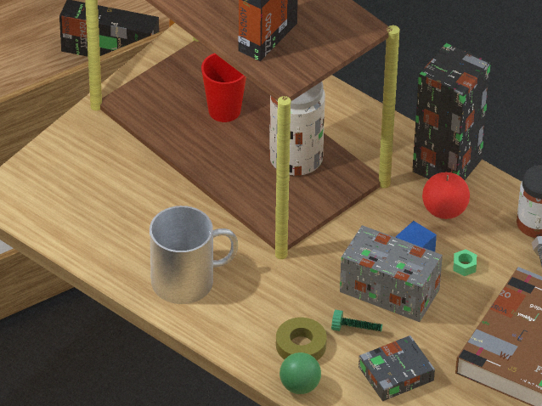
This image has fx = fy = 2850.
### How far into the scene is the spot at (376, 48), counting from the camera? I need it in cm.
540 cm

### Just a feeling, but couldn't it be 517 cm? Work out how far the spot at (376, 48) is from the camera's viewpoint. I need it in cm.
540 cm

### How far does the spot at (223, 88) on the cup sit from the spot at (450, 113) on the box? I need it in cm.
35 cm

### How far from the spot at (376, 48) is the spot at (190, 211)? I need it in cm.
147 cm

